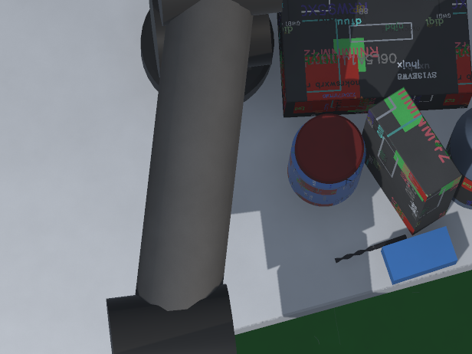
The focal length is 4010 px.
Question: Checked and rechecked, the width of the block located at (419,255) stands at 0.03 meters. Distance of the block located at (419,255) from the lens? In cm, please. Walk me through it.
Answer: Physical size = 3.0 cm (from the question)
Opposite edges: (413, 236), (425, 273)
Apparent size = √((425 - 413)² + (273 - 236)²) = 39 px
Distance = focal length × physical size / apparent size = 4010 × 3.0 / 39 = 308.5 cm
